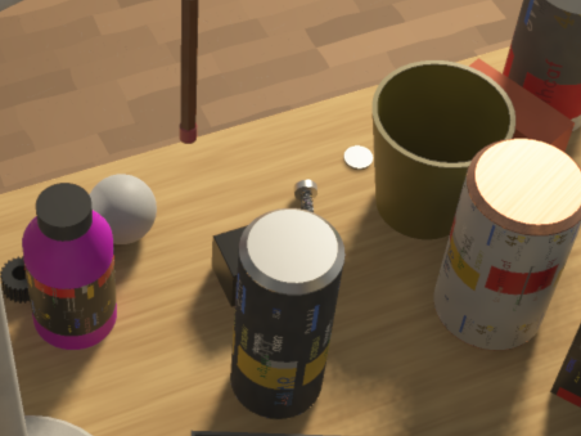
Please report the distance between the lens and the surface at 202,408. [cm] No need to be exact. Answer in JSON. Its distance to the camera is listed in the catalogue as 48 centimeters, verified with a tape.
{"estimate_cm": 48}
